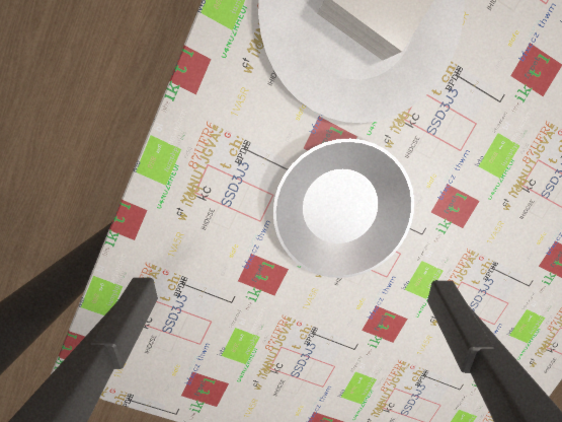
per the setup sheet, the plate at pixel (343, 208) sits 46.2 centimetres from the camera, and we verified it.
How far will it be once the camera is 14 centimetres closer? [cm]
32.2
